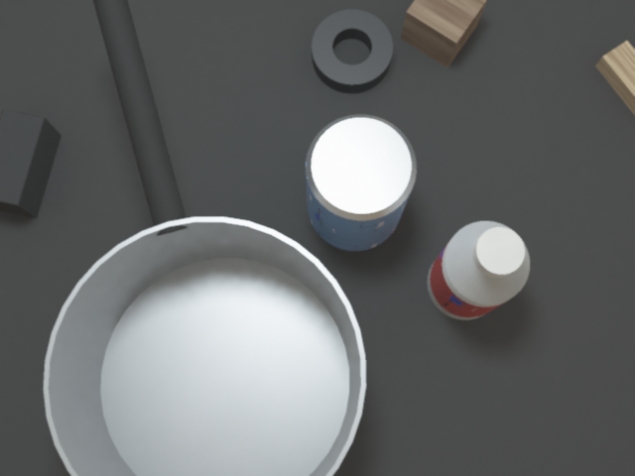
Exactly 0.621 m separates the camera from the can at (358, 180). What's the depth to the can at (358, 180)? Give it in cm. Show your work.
Distance ≈ 62.1 cm, as given
No estimate is needed, so the answer is 62.1 cm.
